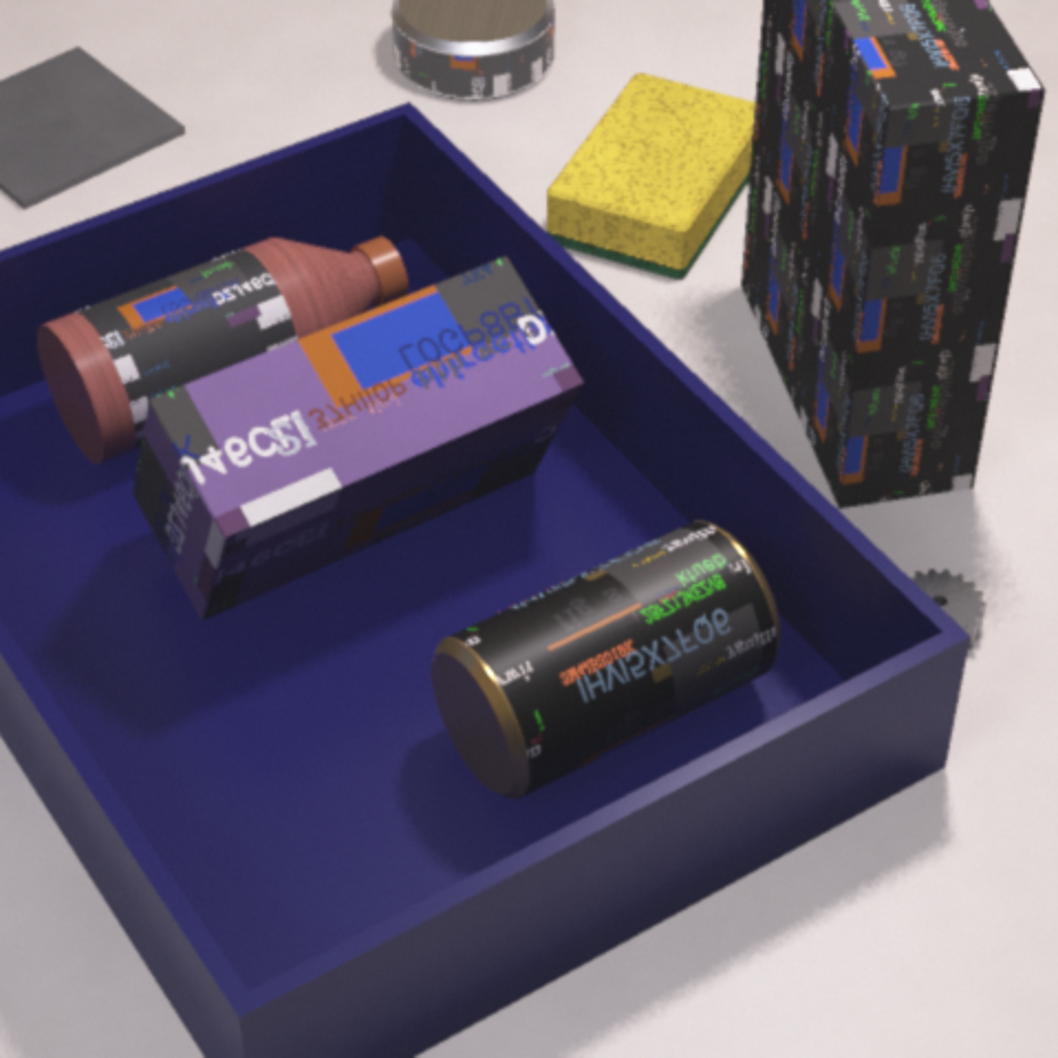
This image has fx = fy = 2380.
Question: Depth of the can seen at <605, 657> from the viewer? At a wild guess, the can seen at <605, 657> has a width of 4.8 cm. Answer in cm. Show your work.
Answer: Real span ~ 6.4 cm
Edges: (569, 581), (645, 733)
Span in pixels = sqrt((645 - 569)**2 + (733 - 581)**2) = 170 px
Distance from the camera = focal length * real span / span in pixels = 2380 * 6.4 / 170 = 89.6 cm
